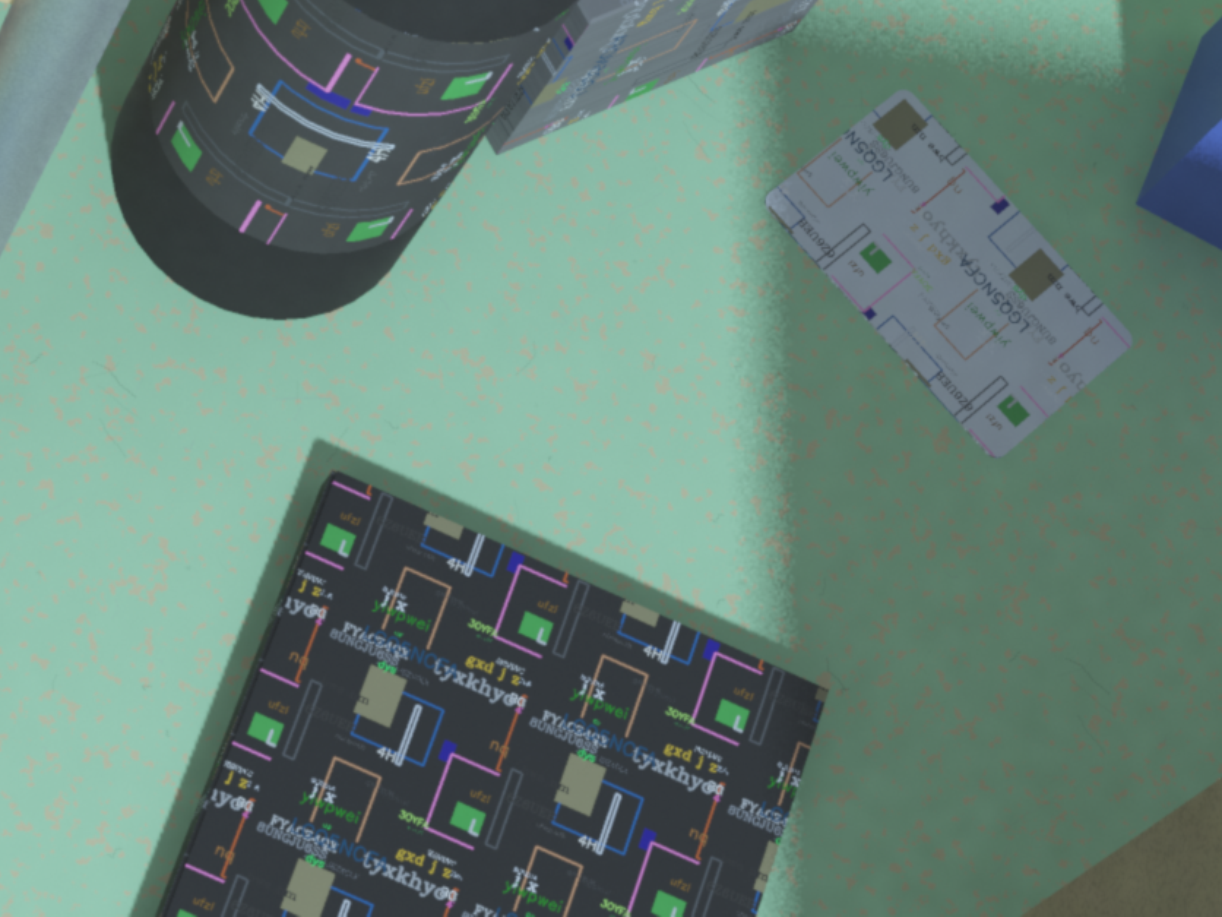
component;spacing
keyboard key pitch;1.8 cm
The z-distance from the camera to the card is 116.3 cm.
